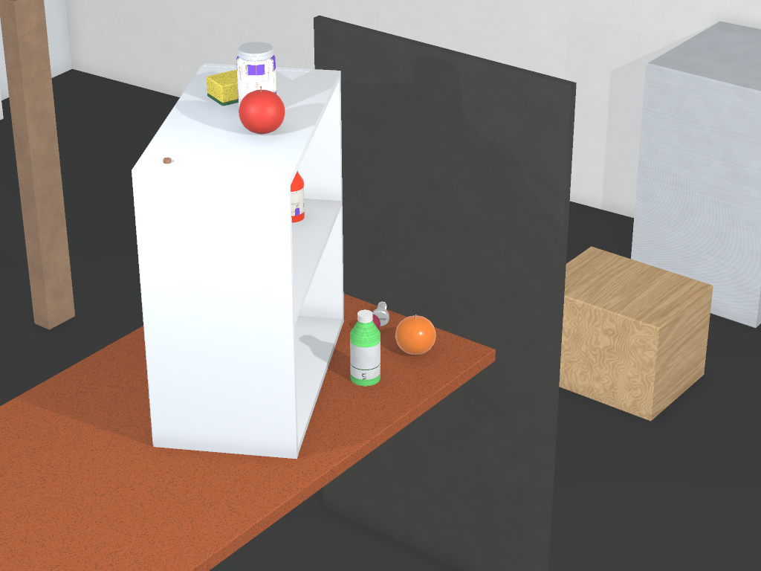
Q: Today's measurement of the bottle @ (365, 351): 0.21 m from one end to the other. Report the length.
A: 0.21 m
